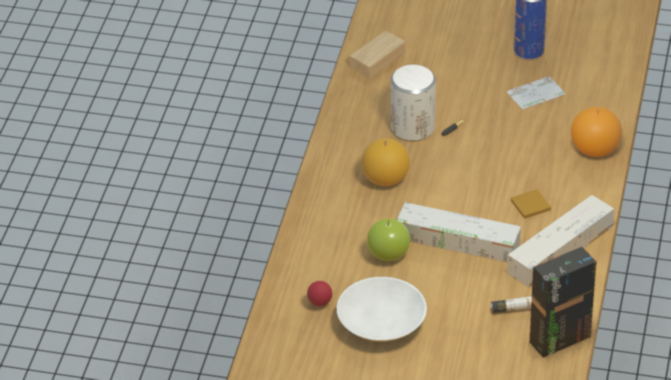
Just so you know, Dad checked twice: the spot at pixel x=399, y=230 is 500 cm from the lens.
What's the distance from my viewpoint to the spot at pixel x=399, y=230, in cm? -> 500 cm
